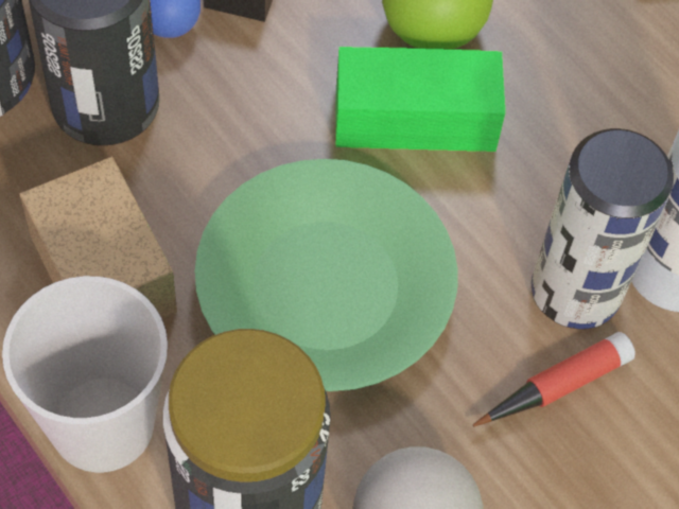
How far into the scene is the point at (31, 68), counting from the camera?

Maybe 938 millimeters.

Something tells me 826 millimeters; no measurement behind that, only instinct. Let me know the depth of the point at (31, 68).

Its depth is about 938 millimeters.

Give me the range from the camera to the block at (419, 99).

About 909 millimeters from the camera.

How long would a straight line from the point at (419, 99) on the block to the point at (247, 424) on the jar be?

286 millimeters or so.

